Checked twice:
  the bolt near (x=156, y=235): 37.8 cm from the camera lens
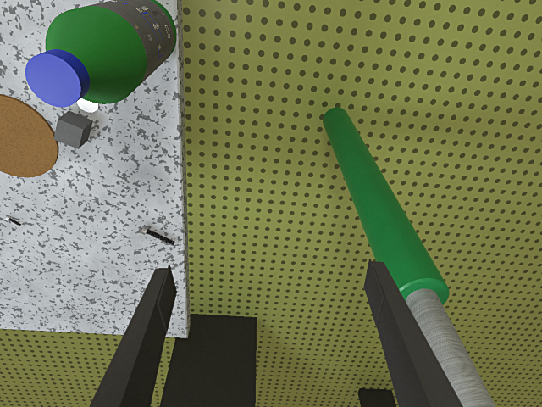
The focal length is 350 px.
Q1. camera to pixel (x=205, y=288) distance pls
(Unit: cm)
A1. 128.3 cm

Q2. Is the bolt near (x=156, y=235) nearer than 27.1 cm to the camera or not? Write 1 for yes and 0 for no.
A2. 0

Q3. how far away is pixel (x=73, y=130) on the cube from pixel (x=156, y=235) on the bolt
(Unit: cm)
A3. 13.3 cm

